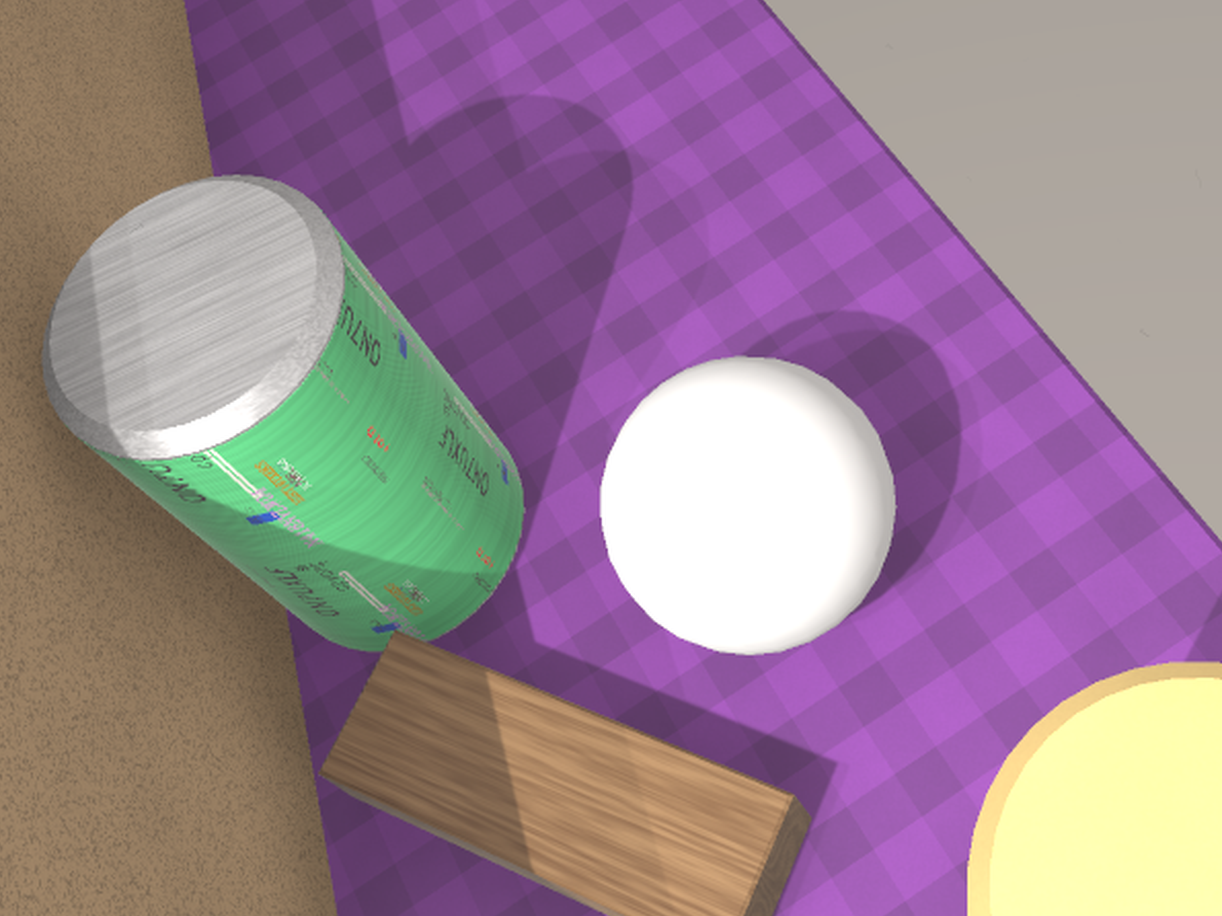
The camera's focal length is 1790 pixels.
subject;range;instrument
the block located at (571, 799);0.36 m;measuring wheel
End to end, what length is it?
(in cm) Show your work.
Distance = 36.0 cm (your figure)
Edges: (360, 697), (781, 892)
Apparent size = √((781 - 360)² + (892 - 697)²) = 464 px
Physical size = distance · apparent size / focal length = 36.0 · 464 / 1790 = 9.3 cm
